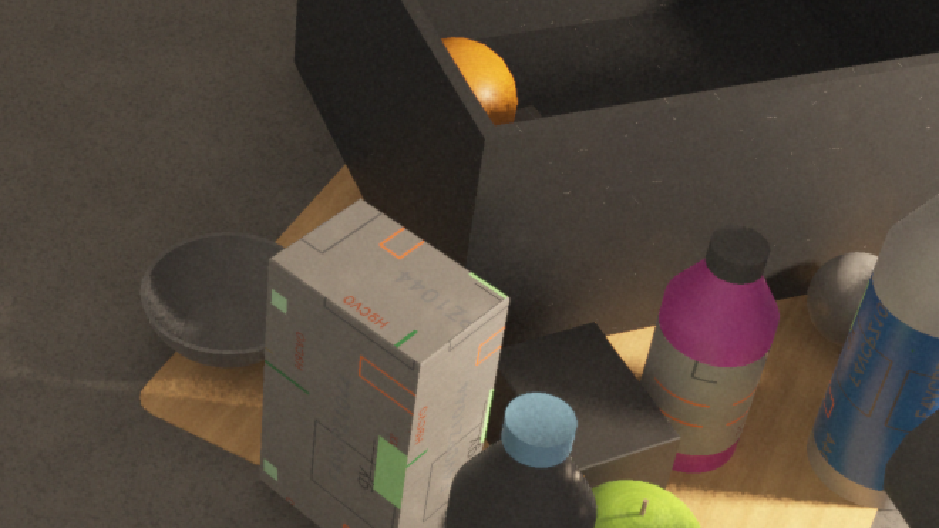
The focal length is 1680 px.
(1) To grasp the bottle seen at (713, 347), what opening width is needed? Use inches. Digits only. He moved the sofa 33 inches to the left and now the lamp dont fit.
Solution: 2.3
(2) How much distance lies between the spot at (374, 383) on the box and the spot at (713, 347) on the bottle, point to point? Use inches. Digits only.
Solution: 7.5
